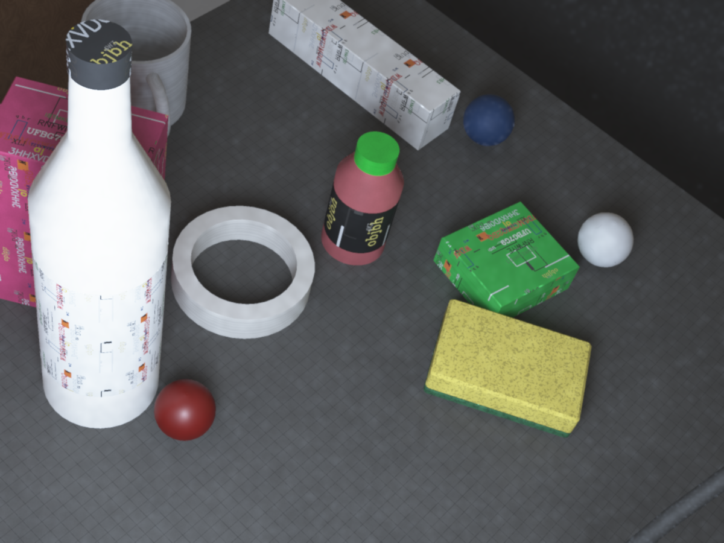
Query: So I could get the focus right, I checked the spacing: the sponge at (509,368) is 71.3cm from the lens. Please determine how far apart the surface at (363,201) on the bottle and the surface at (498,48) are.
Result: 48.8cm.
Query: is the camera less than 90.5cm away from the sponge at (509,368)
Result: Yep.
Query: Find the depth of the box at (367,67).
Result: 83.2cm.
